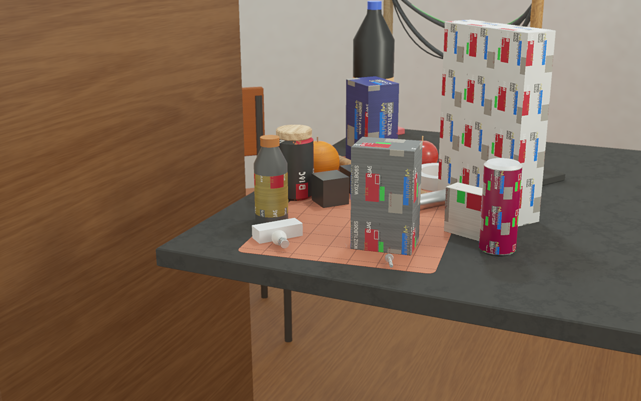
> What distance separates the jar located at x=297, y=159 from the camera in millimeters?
1343 mm.
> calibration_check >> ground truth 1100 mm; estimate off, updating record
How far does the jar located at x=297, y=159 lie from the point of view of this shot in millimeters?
1100 mm.
